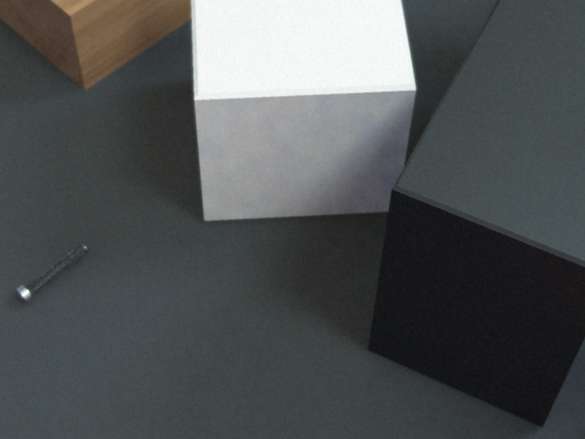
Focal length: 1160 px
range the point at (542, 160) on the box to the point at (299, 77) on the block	6.6 cm
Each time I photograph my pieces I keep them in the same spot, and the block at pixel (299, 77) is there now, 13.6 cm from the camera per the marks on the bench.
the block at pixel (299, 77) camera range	13.6 cm
